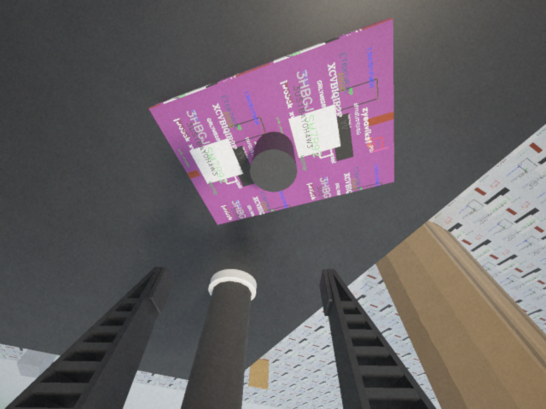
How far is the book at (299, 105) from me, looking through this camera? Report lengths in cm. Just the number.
23
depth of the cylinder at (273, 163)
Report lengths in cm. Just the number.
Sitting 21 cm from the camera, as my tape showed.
21
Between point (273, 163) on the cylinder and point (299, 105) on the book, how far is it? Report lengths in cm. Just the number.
7.1
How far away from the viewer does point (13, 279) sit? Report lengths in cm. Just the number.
44.4
